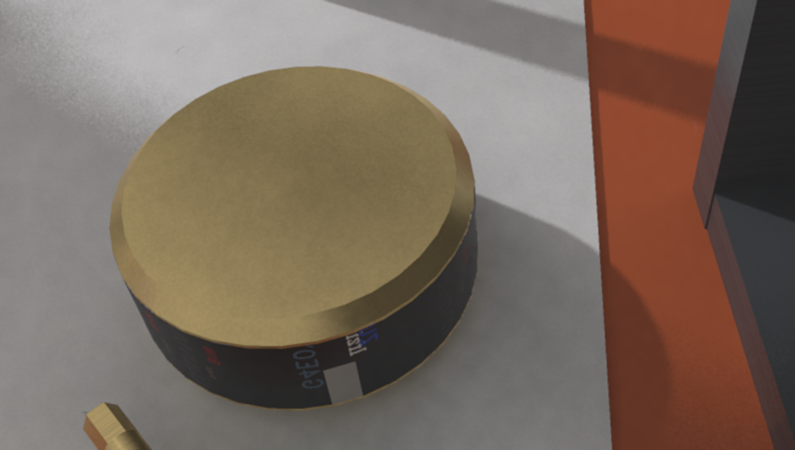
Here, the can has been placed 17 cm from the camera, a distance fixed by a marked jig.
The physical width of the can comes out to 6 cm.
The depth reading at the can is 17 cm.
